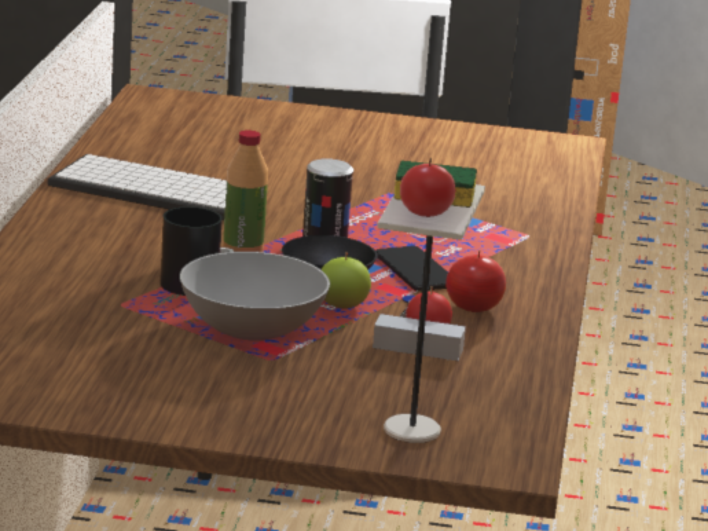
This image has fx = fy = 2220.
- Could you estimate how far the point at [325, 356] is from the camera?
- Approx. 2.84m
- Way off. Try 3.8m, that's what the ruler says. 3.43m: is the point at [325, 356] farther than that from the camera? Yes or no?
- Yes
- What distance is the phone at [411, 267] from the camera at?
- Approx. 4.19m
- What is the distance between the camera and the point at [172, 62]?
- Approx. 8.92m
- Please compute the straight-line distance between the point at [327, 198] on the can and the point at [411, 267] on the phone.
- Approx. 0.21m
